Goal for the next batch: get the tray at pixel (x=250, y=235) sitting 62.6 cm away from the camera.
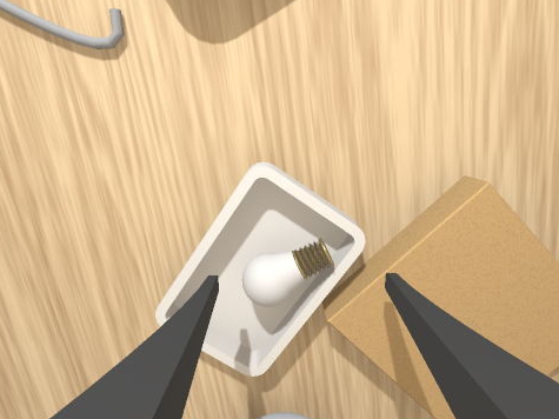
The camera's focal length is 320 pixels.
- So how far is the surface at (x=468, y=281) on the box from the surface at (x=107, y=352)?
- About 21.9 cm
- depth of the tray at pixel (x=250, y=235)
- About 18.4 cm
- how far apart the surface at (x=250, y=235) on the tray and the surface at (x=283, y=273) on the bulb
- About 3.3 cm
